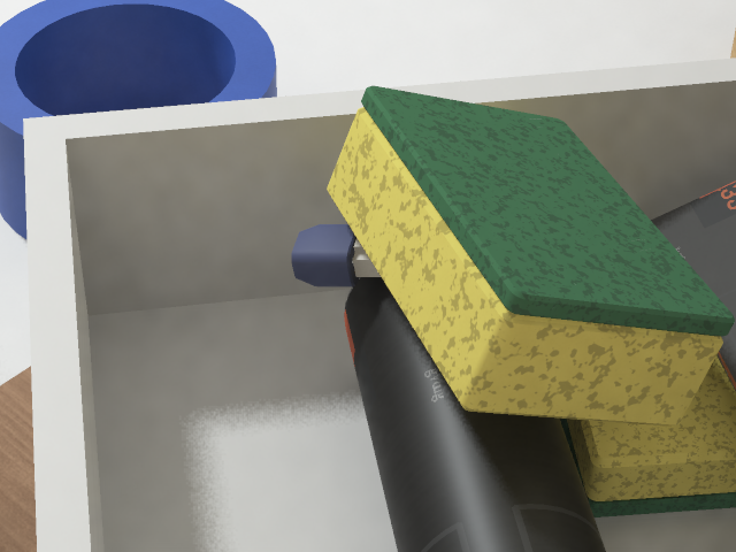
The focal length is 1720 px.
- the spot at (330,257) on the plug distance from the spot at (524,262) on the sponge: 8.8 cm
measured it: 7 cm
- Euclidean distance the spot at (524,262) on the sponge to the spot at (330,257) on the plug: 7 cm
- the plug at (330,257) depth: 39.9 cm
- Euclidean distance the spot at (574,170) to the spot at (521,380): 7 cm
